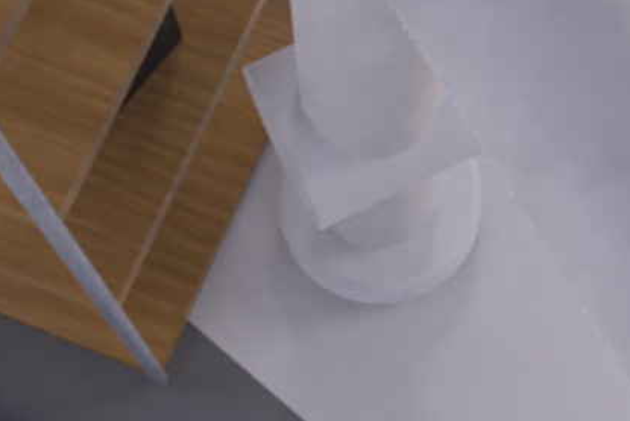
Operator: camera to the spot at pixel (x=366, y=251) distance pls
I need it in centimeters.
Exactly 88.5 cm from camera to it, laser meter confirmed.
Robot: 88.5 cm
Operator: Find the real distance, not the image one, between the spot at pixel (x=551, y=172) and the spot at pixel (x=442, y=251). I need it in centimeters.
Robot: ~42.6 cm
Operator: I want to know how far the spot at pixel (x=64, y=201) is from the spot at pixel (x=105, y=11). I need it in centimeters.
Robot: ~7.6 cm
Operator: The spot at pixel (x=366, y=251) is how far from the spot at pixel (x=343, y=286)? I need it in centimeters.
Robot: ~2.1 cm
